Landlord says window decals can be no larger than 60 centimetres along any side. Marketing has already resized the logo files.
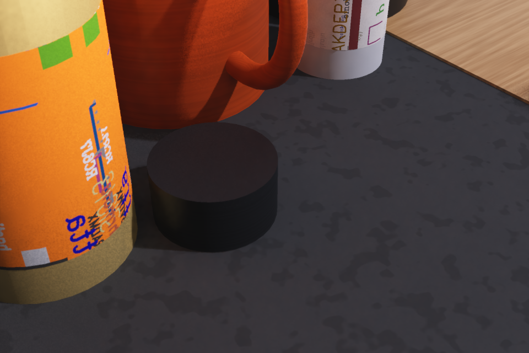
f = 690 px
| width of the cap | 4 centimetres. |
